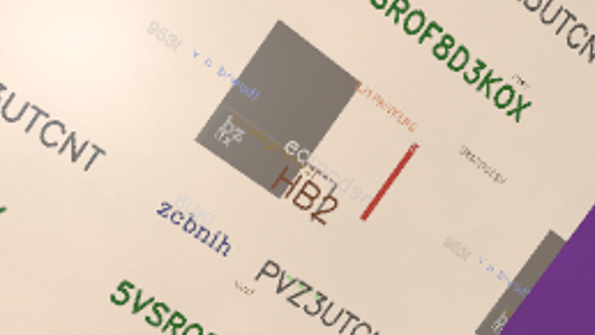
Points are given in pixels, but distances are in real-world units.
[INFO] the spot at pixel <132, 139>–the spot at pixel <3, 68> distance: 3.1 cm
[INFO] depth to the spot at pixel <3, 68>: 15.7 cm
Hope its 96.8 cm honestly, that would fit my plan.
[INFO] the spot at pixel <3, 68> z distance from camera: 15.7 cm
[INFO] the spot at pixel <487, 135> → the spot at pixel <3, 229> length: 11.4 cm
